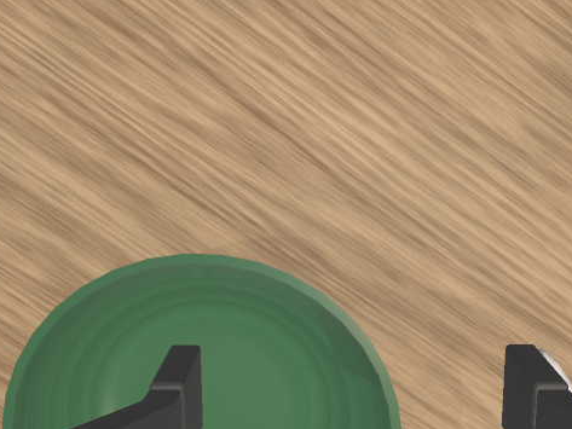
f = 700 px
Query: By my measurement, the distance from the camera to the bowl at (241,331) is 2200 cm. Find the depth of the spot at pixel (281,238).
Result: around 22.4 cm
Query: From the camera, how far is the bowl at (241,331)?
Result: It looks closer to 22.7 cm, so I'd double-check that 2200 cm.
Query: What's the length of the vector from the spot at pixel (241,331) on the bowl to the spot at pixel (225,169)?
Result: around 5.3 cm
